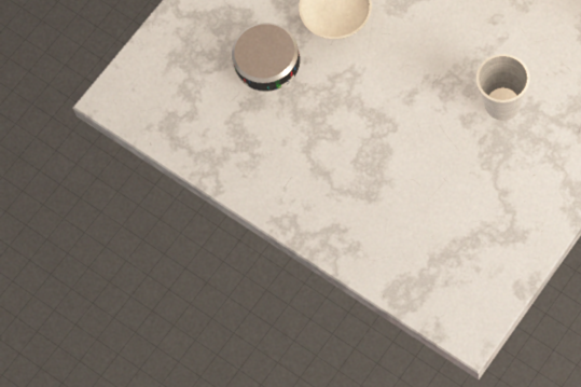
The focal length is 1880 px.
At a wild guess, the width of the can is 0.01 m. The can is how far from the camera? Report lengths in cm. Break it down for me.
Real size ≈ 8.2 cm
Edge pixels: (234, 64), (297, 49)
Apparent size = √((297 - 234)² + (64 - 49)²) = 65 px
Depth = focal length · real size / apparent size = 1880 · 8.2 / 65 = 237.2 cm
